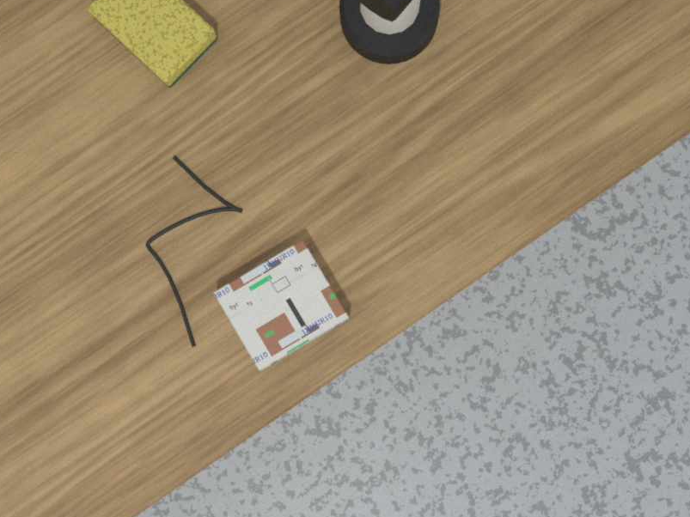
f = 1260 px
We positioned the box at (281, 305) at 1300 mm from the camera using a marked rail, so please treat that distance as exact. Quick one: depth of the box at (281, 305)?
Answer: 1300 mm
